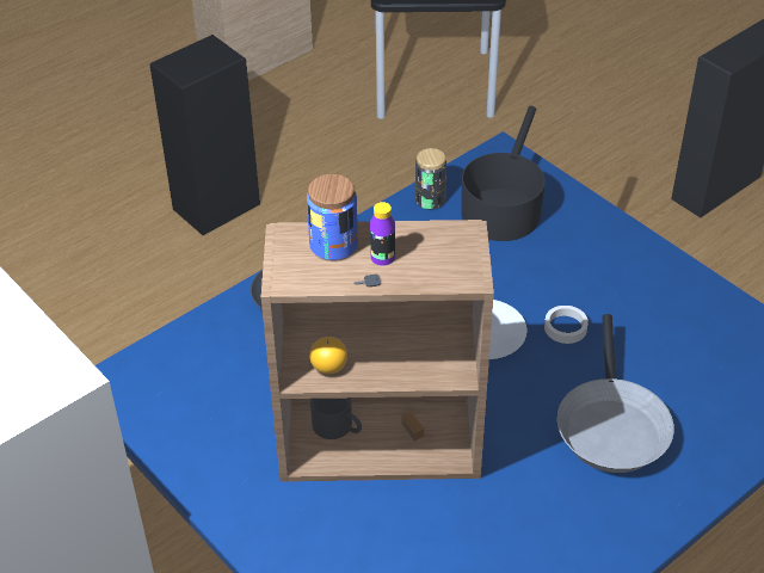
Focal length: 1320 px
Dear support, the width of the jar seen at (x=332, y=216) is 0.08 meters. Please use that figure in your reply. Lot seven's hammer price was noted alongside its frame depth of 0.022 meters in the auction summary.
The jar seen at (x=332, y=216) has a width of 0.08 meters.
